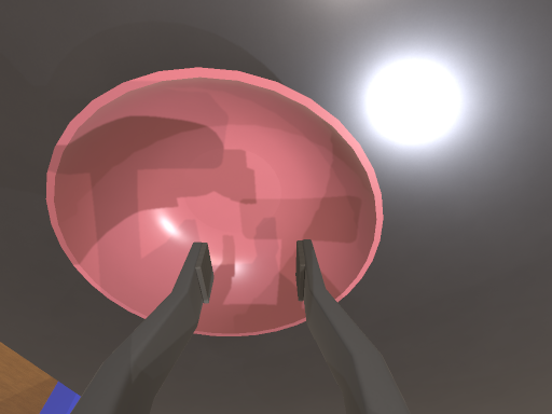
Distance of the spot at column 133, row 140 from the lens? 138 millimetres
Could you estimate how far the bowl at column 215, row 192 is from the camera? 172 millimetres
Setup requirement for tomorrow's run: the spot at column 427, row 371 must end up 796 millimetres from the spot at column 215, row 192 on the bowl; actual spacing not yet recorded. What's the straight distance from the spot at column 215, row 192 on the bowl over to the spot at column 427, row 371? 305 millimetres
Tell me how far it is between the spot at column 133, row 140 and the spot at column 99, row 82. 35 millimetres
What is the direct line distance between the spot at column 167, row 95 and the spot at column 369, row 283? 194 millimetres
